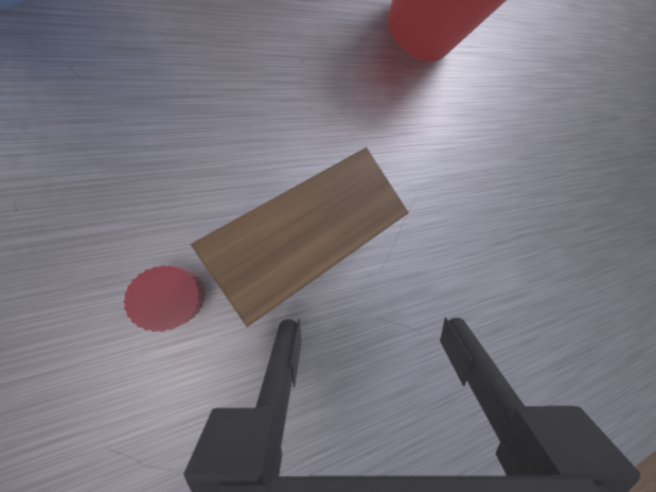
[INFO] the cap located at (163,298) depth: 12 cm.
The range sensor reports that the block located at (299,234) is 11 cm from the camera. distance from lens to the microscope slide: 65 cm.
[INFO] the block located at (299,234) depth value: 11 cm.
